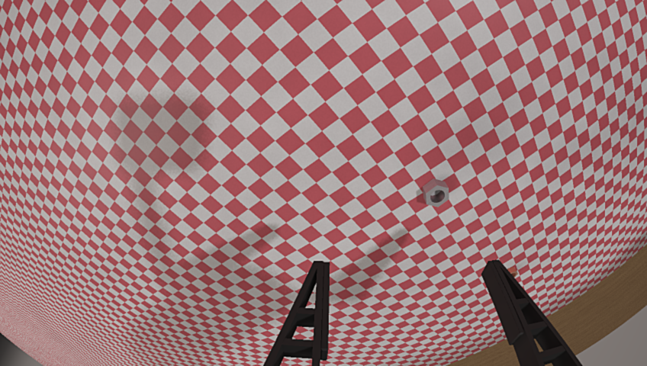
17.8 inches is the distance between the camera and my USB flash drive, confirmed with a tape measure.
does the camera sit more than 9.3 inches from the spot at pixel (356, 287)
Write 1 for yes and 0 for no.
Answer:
0
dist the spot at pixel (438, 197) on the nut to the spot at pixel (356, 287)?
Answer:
3.5 inches.
